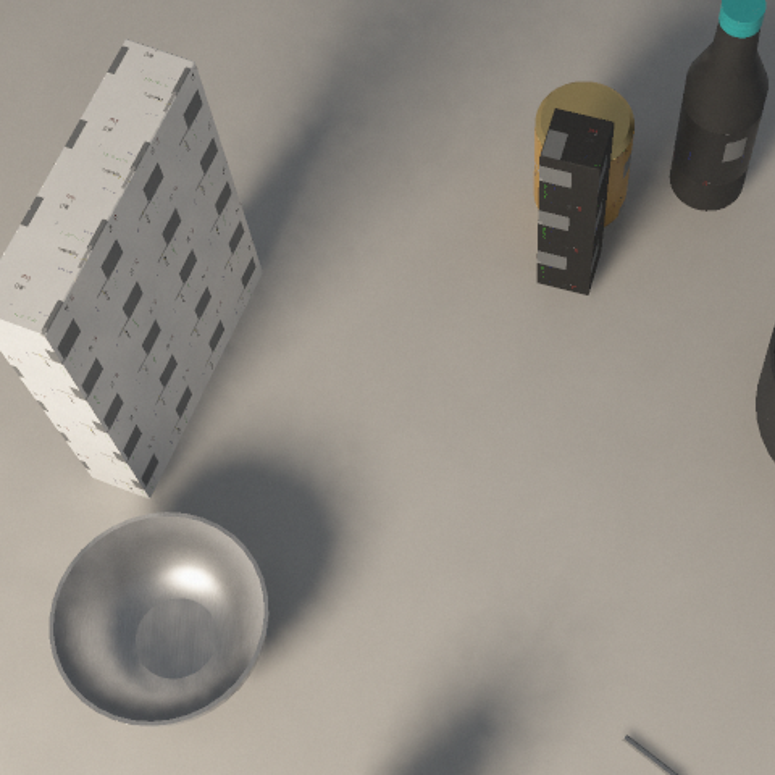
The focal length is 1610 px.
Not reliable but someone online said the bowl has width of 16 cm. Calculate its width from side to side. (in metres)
0.145
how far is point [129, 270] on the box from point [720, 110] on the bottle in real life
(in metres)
0.433
